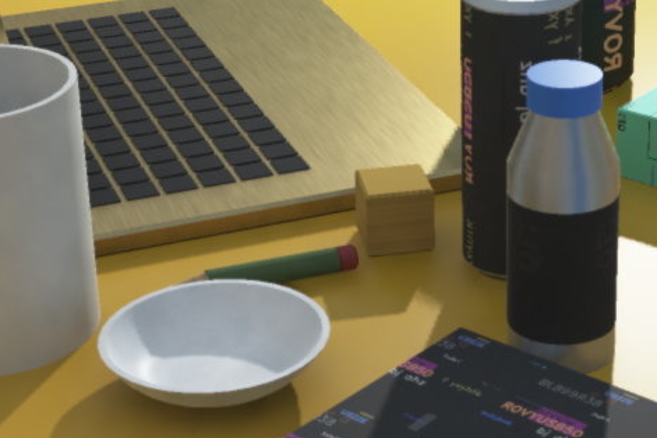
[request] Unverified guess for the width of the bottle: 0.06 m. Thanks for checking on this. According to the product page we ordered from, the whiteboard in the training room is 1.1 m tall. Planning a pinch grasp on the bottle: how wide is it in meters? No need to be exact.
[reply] roughly 0.04 m
